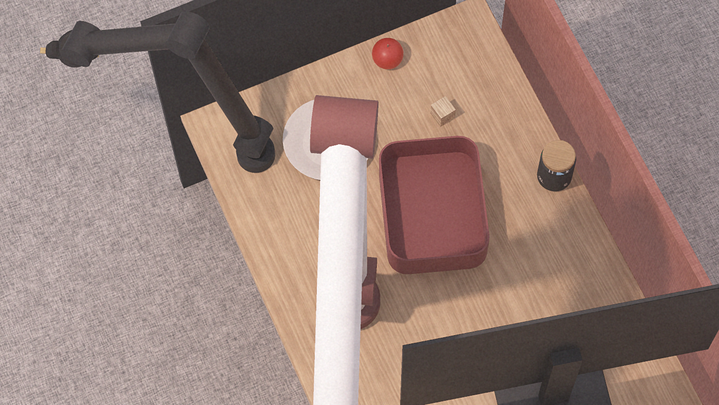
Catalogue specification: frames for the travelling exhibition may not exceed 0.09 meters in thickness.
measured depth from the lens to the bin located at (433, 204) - 3.78 meters
